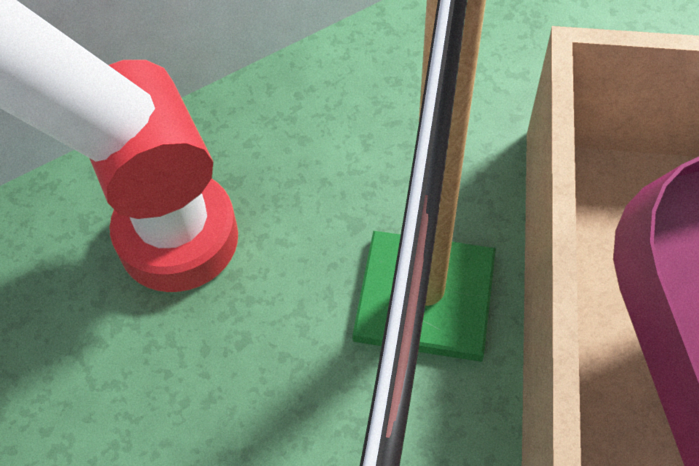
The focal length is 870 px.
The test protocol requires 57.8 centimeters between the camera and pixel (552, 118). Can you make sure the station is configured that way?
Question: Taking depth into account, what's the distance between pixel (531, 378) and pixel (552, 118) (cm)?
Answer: 17 cm

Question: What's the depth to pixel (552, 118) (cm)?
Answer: 57.2 cm

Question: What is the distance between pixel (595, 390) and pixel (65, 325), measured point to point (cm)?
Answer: 37.9 cm

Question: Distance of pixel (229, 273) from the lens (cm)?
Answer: 65.5 cm

